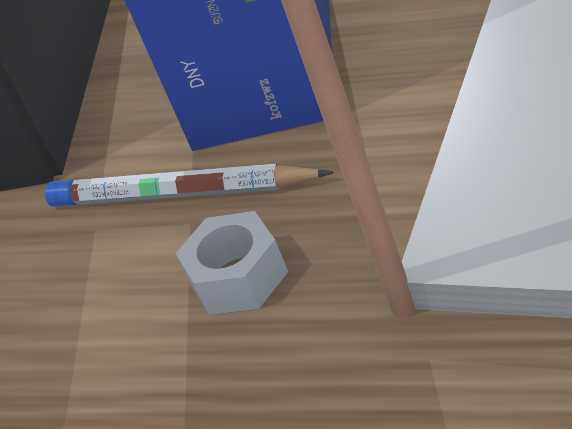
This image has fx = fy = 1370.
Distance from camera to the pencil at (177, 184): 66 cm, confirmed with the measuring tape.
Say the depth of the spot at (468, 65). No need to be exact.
That's 68 cm.
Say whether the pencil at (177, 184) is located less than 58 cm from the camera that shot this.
Nope
